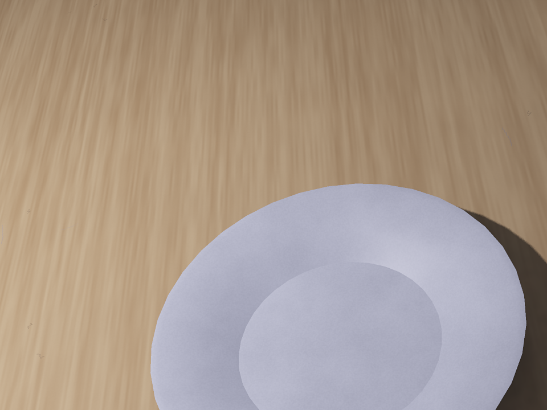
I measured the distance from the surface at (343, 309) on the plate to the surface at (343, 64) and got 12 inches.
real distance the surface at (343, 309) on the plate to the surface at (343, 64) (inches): 12
